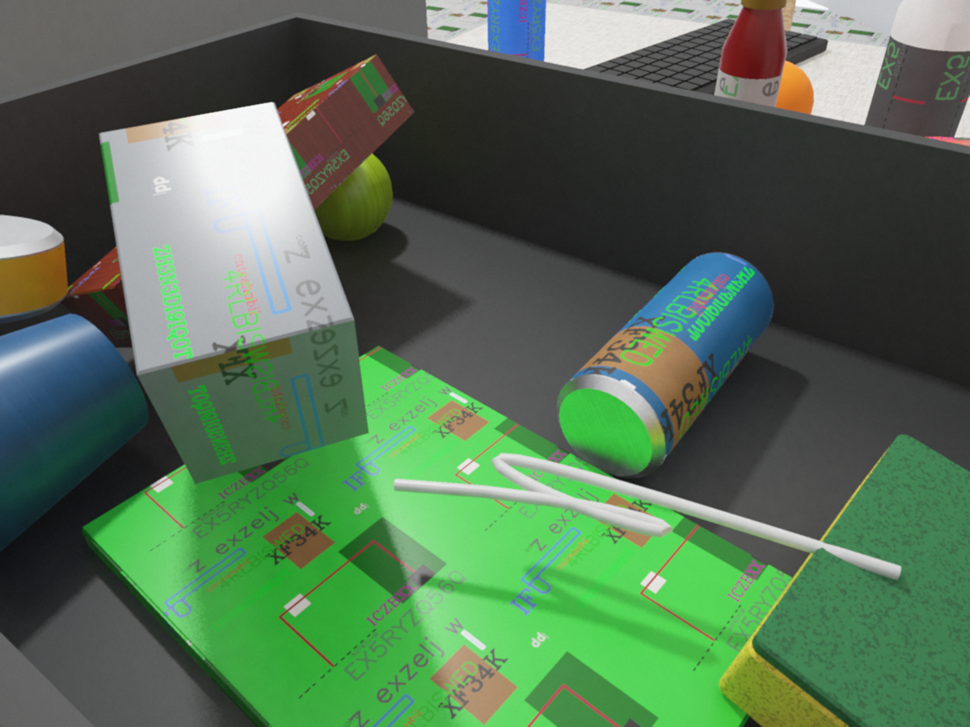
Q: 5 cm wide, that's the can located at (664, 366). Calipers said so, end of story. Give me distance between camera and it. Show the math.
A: Physical size ~ 5.0 cm (as stated)
Edges: (629, 322), (708, 402)
Size in pixels = sqrt((708 - 629)**2 + (402 - 322)**2) = 112 px
Focal length ~ 780 px
Depth = focal length * physical size / size in pixels = 780 * 5.0 / 112 = 34.8 cm
